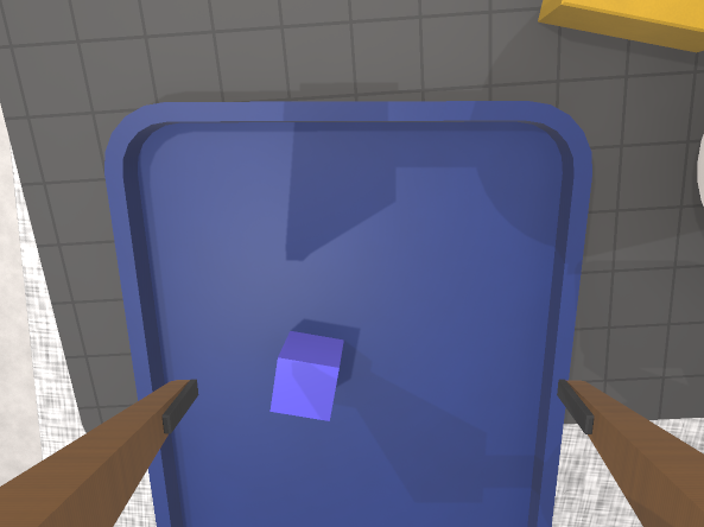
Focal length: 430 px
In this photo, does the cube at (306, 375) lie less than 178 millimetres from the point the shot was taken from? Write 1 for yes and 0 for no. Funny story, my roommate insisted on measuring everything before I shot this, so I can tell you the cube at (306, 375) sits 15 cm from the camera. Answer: 1.
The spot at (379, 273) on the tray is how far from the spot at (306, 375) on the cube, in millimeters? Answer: 44
